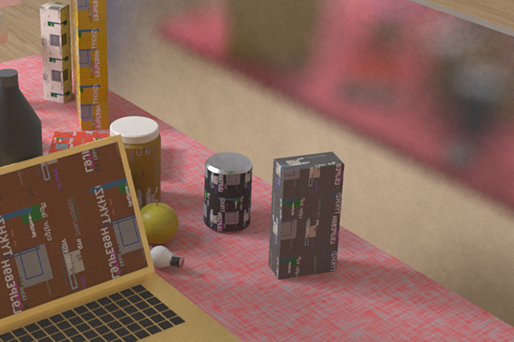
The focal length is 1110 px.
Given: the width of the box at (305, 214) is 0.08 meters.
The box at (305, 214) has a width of 0.08 meters.
